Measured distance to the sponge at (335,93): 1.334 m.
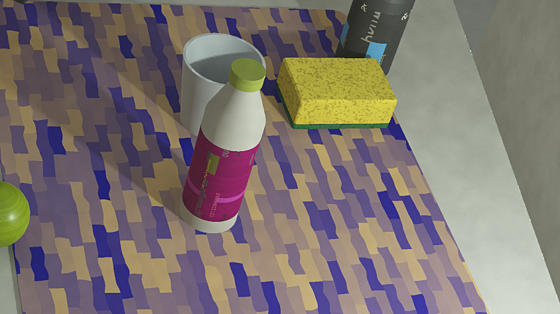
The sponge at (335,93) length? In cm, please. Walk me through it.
Distance: about 133.4 cm (as stated)
Edge pixels: (278, 93), (393, 93)
Apparent size = 393 - 278 = 115 px
Focal length: about 1290 px
Real size = distance * apparent size / focal length = 133.4 * 115 / 1290 = 11.9 cm
